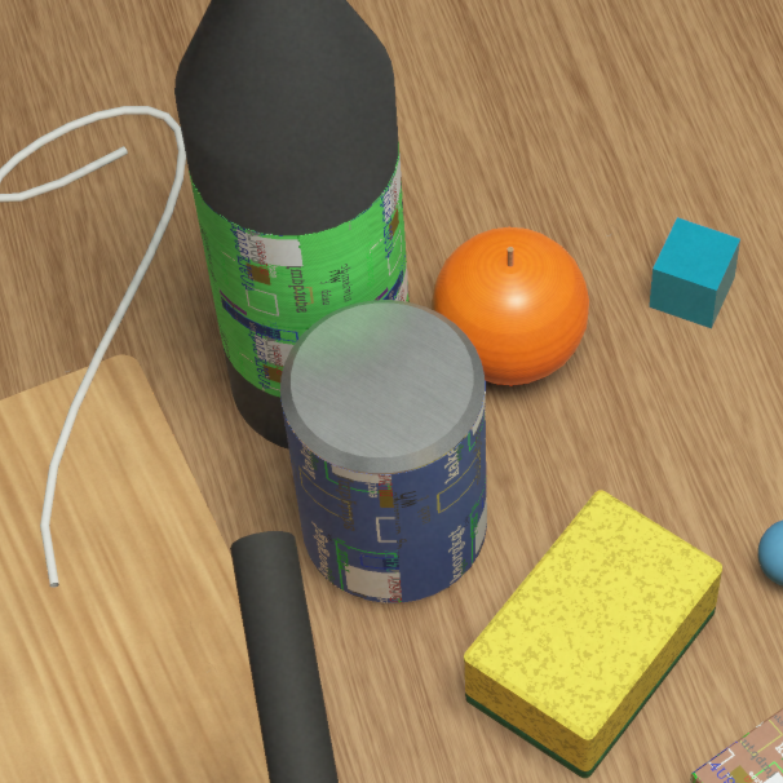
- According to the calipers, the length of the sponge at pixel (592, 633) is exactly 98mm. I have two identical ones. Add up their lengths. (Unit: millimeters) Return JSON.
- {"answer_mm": 196}
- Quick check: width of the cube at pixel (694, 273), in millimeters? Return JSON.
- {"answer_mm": 32}
